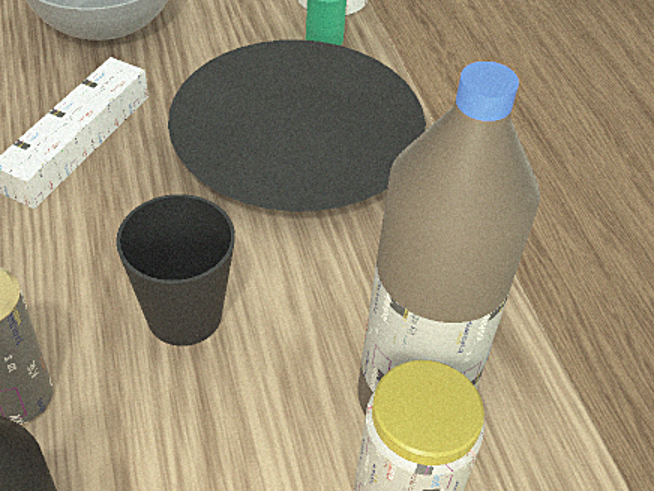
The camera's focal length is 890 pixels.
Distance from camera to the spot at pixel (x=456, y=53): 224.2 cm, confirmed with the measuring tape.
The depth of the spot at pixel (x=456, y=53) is 224.2 cm.
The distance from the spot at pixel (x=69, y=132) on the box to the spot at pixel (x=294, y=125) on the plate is 22.2 cm.
